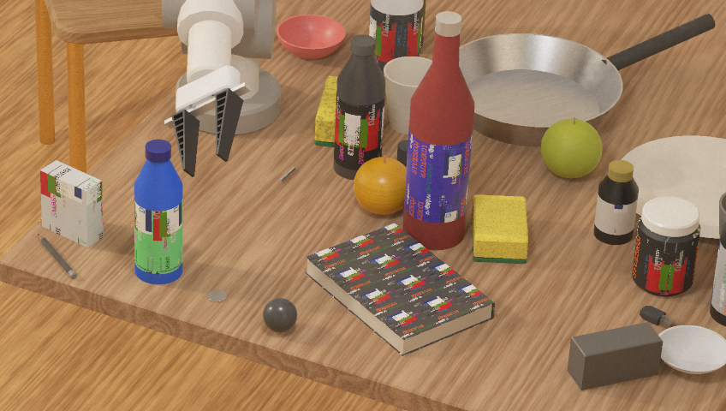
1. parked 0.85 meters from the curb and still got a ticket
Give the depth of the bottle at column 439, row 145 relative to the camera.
2.9 meters
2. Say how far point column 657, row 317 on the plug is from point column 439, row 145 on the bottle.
0.32 meters
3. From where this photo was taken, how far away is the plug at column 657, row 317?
2.86 meters
